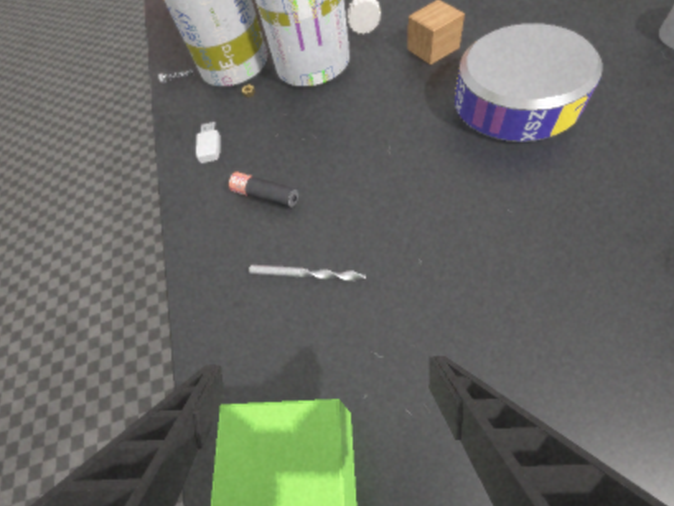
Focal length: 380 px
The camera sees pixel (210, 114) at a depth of 328 mm.
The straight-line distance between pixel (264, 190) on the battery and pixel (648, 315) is 228 mm.
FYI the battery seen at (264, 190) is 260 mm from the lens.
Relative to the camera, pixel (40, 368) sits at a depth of 1082 mm.
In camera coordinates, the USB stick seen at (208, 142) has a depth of 298 mm.
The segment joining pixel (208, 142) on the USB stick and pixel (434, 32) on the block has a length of 195 mm.
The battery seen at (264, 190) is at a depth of 260 mm.
